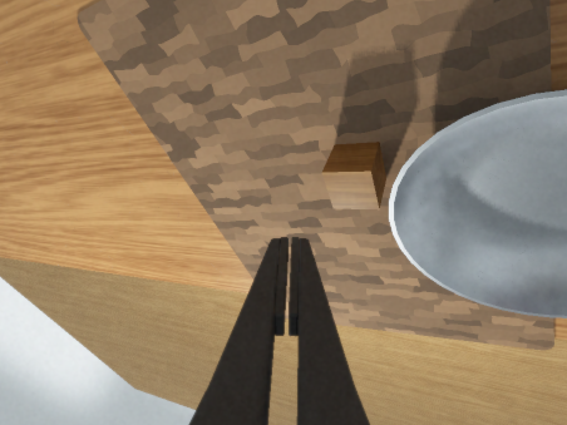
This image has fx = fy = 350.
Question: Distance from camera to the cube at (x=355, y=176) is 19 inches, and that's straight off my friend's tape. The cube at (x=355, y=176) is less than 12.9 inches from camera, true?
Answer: no

